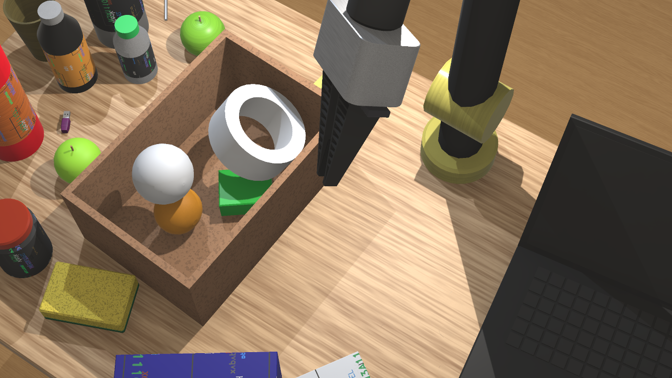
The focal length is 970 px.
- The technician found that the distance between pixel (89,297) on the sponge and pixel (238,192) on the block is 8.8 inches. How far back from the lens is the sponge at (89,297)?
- The camera is 45.9 inches from the sponge at (89,297).
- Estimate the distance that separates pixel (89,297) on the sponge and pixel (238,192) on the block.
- It comes to 8.8 inches.
